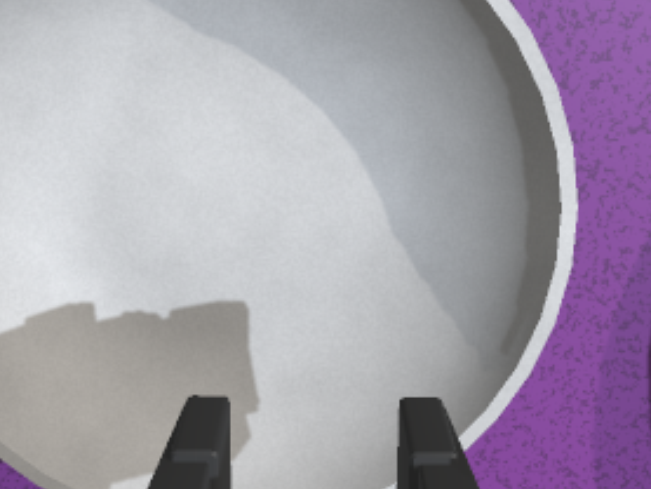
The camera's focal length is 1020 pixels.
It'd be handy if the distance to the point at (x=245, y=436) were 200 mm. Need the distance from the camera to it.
221 mm
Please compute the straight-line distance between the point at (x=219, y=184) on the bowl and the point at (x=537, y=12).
74 mm
